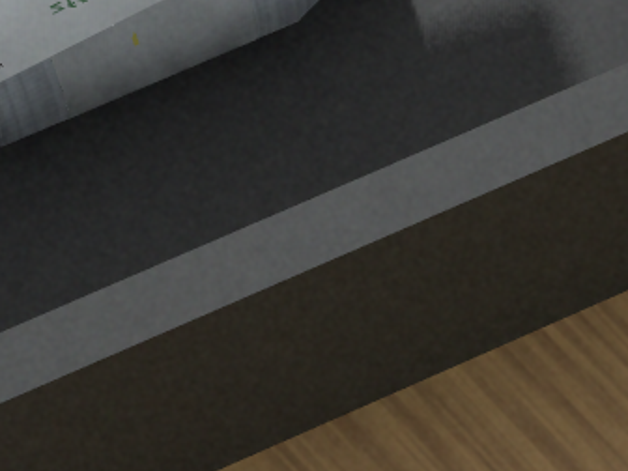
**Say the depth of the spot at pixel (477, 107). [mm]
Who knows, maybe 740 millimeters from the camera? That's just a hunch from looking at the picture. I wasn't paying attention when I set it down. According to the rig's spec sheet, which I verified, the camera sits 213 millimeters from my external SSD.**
Approximately 757 millimeters

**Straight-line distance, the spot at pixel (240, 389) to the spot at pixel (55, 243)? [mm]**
Approximately 82 millimeters

